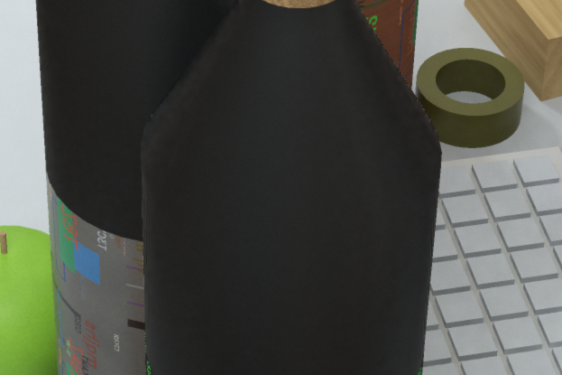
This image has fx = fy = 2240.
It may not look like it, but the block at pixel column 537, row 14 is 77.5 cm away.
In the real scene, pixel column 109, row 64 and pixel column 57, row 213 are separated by 6.4 cm, point to point.
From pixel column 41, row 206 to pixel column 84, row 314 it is 15.9 cm.
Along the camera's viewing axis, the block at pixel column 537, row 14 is 77.5 cm out.
